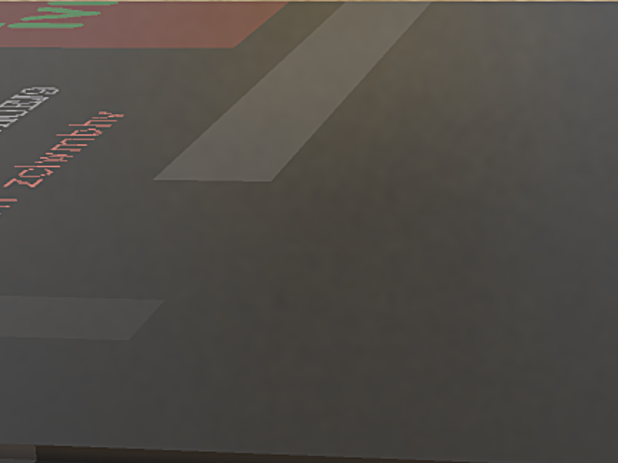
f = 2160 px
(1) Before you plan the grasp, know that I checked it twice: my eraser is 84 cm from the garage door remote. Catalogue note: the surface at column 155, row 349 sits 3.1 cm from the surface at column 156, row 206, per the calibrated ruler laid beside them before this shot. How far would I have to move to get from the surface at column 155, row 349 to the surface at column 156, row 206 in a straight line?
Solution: 3.1 cm.
